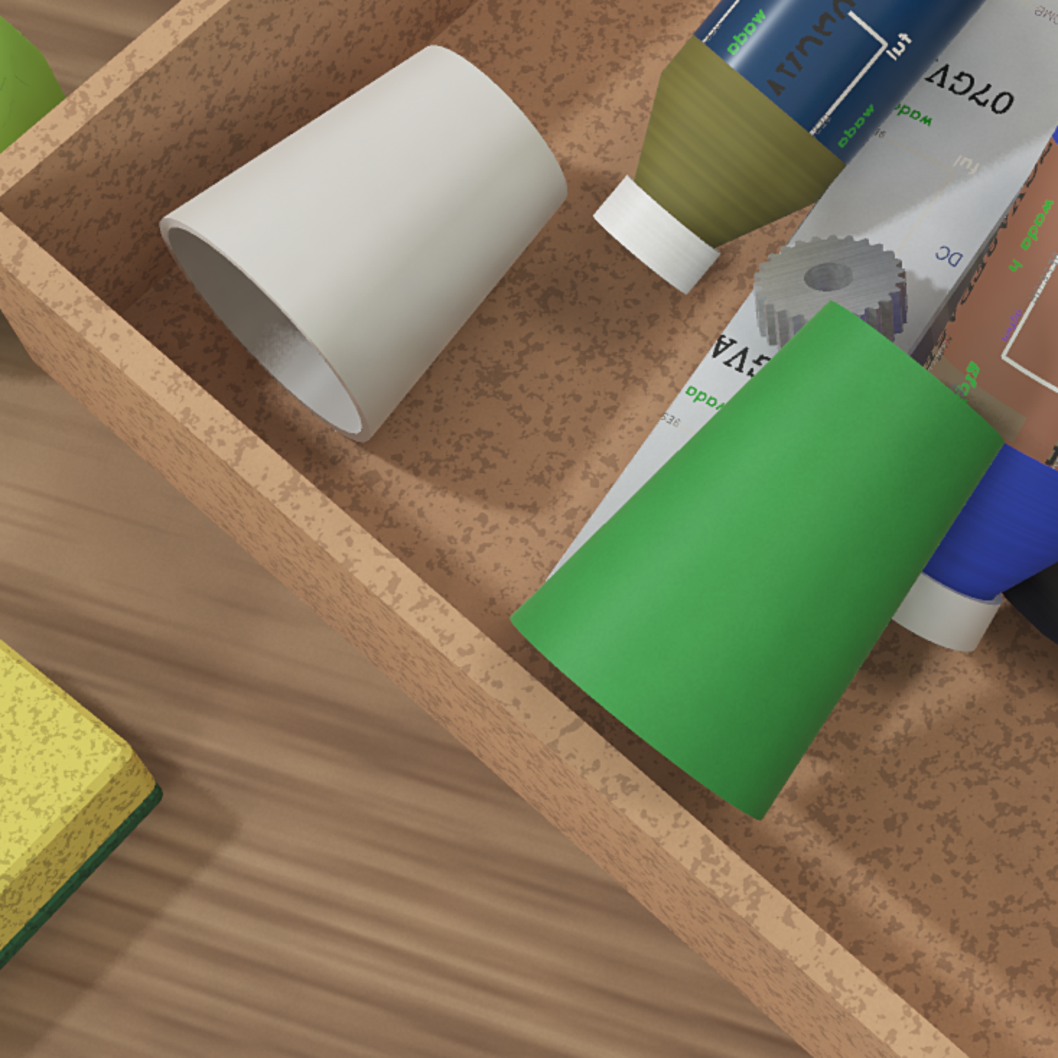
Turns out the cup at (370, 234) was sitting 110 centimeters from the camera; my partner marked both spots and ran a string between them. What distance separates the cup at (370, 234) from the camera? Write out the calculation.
Distance ≈ 110.0 cm (your figure)
So the depth is 110.0 cm.
